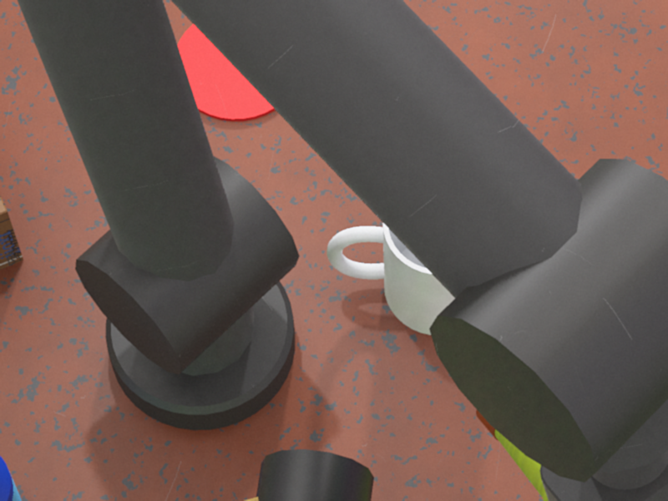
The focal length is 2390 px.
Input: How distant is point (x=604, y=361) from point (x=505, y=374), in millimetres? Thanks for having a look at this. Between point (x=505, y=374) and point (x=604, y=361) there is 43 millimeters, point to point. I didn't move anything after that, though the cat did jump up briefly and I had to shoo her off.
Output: 43 millimeters.
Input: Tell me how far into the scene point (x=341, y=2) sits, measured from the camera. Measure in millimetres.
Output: ~991 millimeters.
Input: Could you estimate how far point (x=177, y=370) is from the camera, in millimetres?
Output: ~1445 millimeters.
